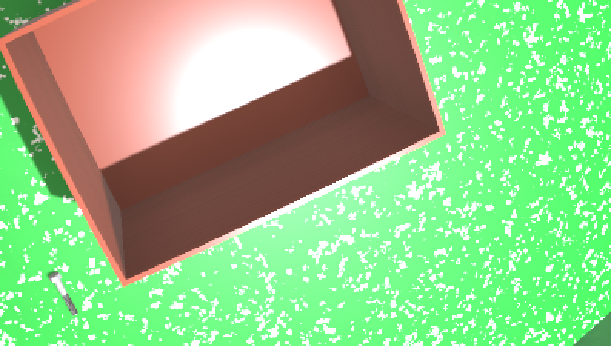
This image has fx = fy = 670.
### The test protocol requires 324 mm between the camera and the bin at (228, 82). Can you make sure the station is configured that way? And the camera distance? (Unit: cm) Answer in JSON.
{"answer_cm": 34.9}

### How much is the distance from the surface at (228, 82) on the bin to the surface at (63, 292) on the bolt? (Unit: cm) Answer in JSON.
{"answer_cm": 15.1}

